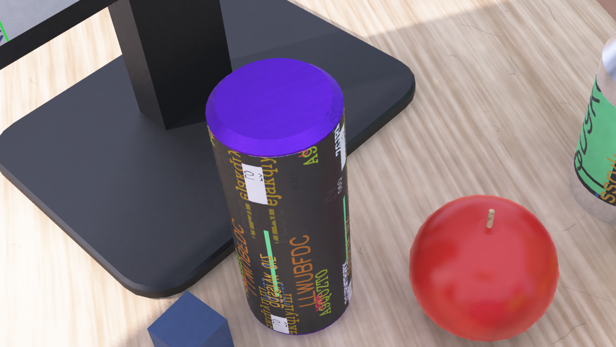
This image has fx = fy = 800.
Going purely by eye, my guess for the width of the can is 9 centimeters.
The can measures 5 centimeters across.
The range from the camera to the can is 30 centimeters.
